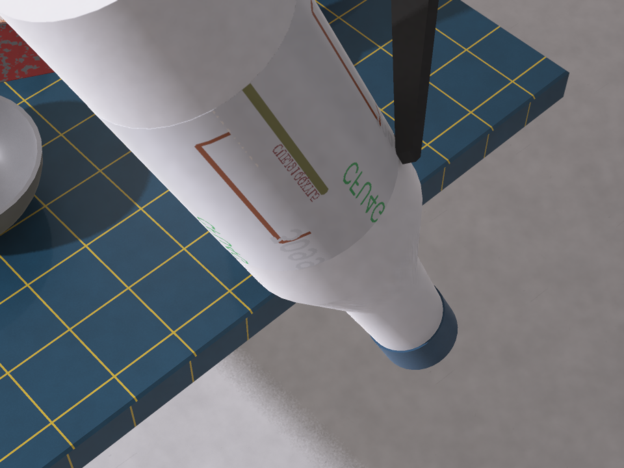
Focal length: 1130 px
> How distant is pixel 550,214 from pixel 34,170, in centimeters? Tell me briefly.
Approximately 110 cm.
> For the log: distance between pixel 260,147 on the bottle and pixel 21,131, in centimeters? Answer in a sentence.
It comes to 51.6 cm.
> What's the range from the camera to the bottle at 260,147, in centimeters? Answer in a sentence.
It's roughly 26.9 cm from the lens.
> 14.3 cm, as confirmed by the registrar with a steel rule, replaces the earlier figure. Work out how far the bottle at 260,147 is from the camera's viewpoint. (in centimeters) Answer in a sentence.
It's 14.3 cm.
